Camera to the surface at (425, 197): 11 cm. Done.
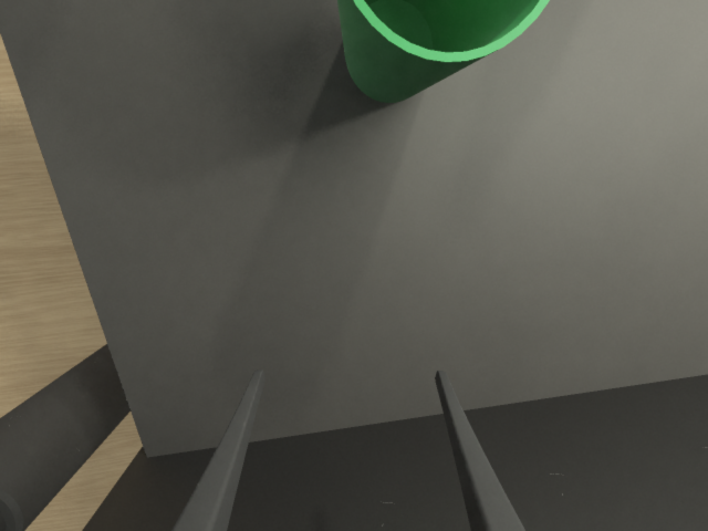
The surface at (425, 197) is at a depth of 11 cm.
